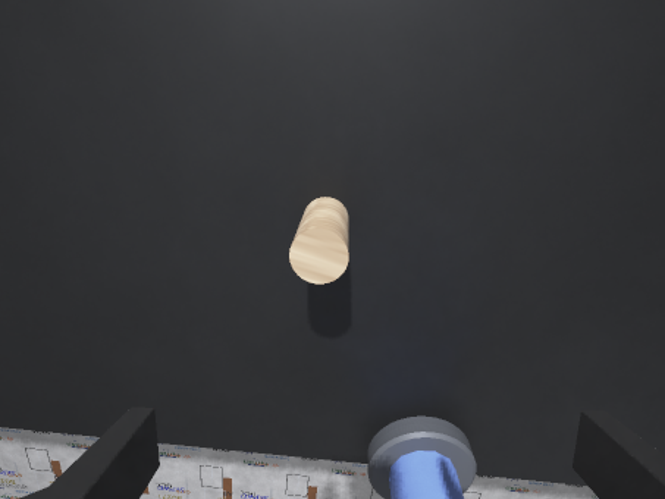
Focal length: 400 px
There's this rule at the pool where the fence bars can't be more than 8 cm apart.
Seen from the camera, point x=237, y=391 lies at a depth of 32 cm.
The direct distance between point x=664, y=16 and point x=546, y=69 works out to 6 cm.
